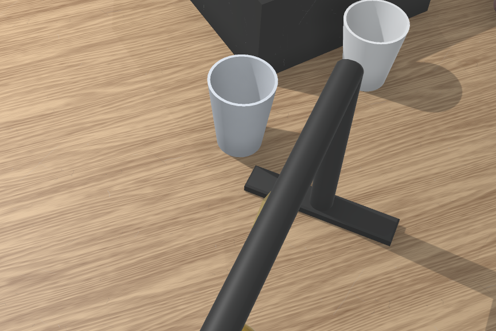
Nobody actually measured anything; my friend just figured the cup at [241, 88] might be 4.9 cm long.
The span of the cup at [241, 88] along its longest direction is 11 cm.
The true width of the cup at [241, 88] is 6.4 cm.
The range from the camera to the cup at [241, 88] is 81.9 cm.
